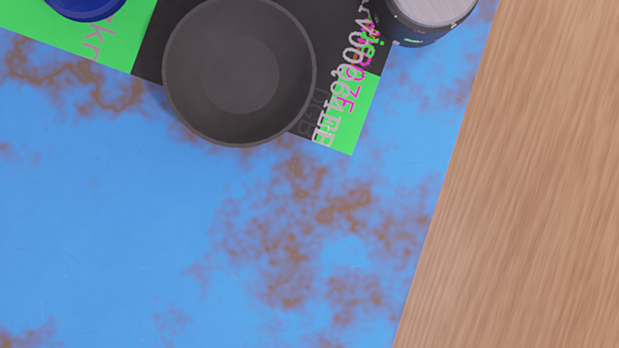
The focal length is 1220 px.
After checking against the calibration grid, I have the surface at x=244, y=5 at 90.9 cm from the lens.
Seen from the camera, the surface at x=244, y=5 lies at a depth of 90.9 cm.
